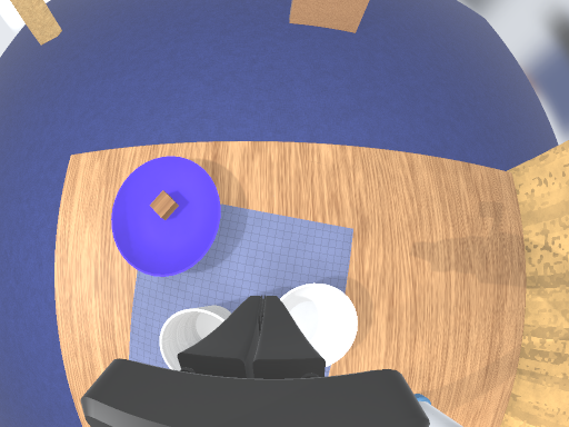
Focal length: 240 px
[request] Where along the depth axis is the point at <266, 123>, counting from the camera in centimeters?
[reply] 110.9
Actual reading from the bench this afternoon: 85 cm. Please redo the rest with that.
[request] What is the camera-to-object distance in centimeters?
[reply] 85
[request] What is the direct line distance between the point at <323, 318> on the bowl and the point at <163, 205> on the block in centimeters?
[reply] 21.7
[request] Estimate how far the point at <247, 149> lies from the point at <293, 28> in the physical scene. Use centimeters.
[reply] 118.7
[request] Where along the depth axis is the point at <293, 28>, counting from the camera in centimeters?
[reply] 101
